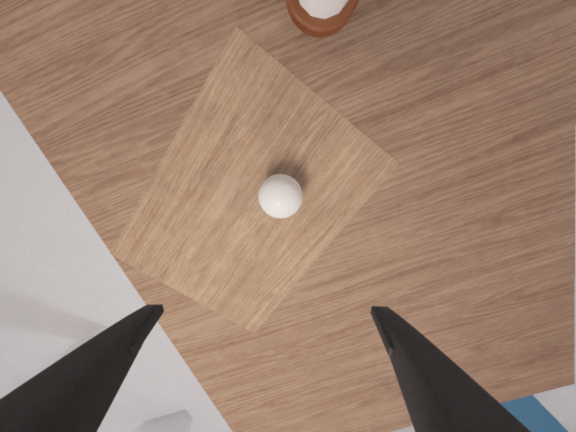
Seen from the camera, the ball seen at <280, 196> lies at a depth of 0.304 metres.
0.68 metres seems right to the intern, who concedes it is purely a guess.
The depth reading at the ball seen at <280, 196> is 0.304 metres.
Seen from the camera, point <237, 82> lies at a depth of 0.318 metres.
